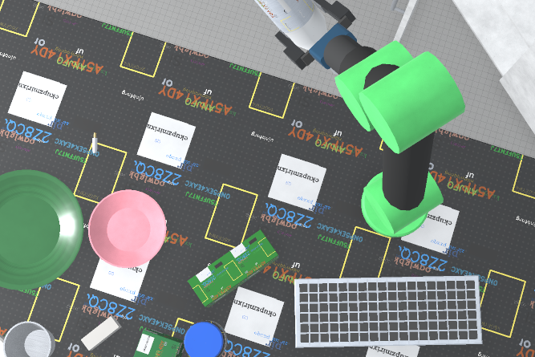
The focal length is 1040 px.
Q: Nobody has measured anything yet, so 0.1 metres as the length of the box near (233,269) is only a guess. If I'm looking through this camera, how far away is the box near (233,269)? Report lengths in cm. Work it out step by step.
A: True size ≈ 16.4 cm
Endpoints: (196, 295), (269, 243)
Size in the image = √((269 − 196)² + (295 − 243)²) = 90 px
Distance = focal length × true size ÷ size in the image = 1040 × 16.4 ÷ 90 = 189.5 cm
